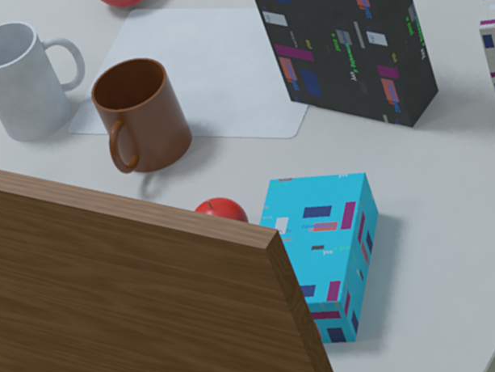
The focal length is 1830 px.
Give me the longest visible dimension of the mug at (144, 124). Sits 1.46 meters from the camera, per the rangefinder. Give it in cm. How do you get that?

Depth = 146.0 cm (from the question)
Edge pixels: (123, 62), (159, 169)
Span in the image = √((159 − 123)² + (169 − 62)²) = 113 px
True span = depth × span in the image ÷ focal length = 146.0 × 113 ÷ 1830 = 9.0 cm
